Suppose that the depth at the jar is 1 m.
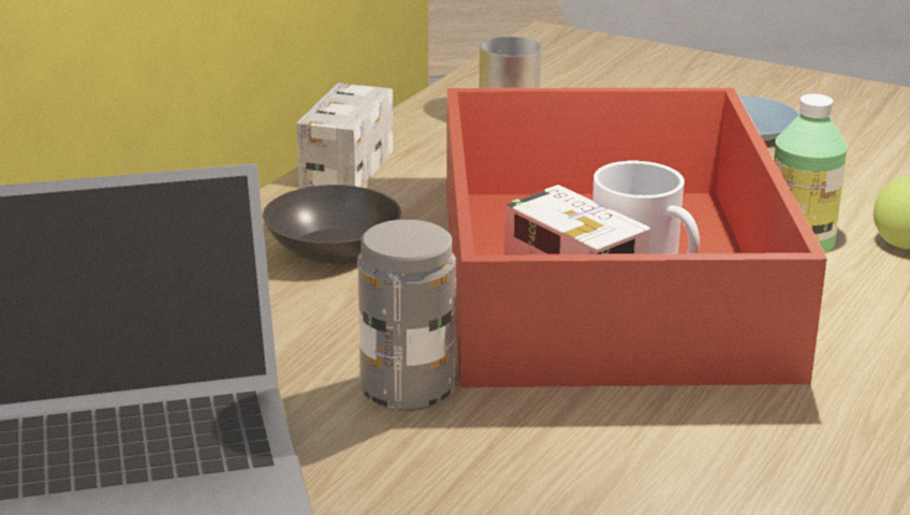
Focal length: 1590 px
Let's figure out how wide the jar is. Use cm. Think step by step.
Distance ≈ 100.0 cm (as stated)
Edge pixels: (358, 315), (454, 315)
Apparent size = 454 - 358 = 96 px
Real size = distance * apparent size / focal length = 100.0 * 96 / 1590 = 6.0 cm
